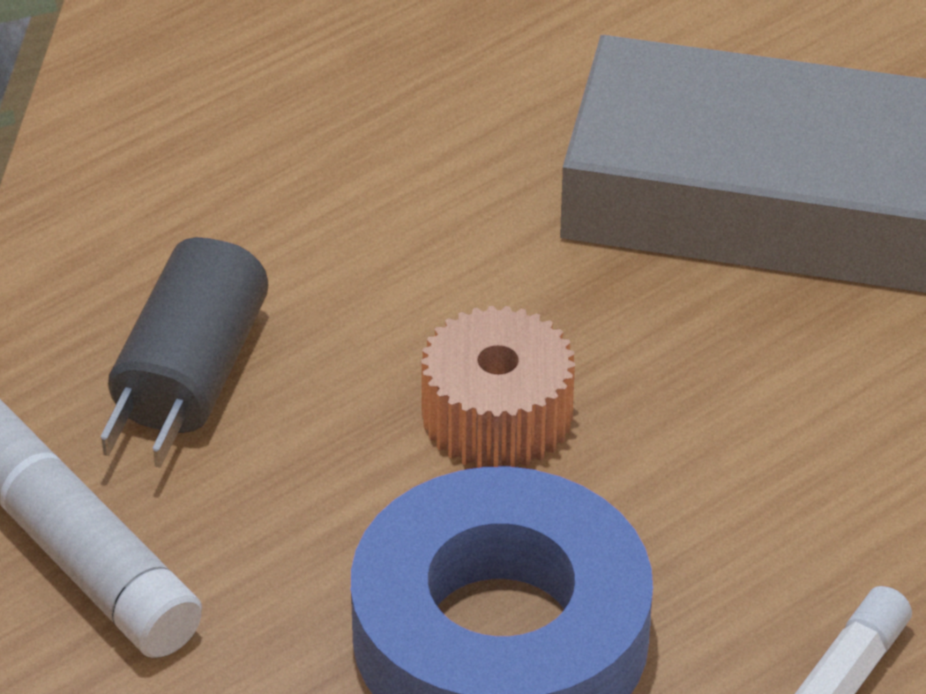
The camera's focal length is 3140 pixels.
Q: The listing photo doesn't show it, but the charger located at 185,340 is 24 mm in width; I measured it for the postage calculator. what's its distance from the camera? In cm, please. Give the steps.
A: True size = 2.4 cm (given)
Opposite edges: (131, 331), (227, 376)
Size in pixels = √((227 − 131)² + (376 − 331)²) = 106 px
Depth = focal length × true size / size in pixels = 3140 × 2.4 / 106 = 71.1 cm
